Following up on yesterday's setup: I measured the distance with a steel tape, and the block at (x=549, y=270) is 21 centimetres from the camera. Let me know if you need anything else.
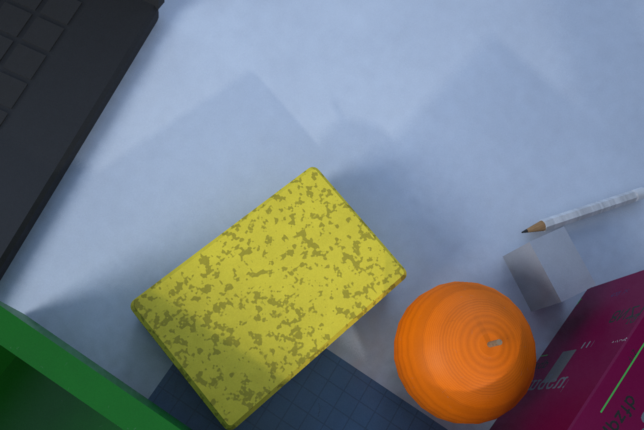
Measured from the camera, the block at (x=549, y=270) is 21 centimetres away.
